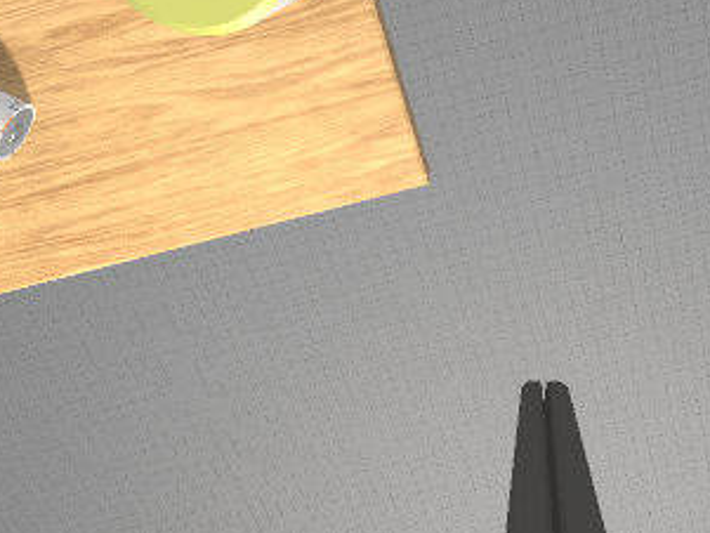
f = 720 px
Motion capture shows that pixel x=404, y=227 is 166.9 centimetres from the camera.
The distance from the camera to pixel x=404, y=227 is 166.9 centimetres.
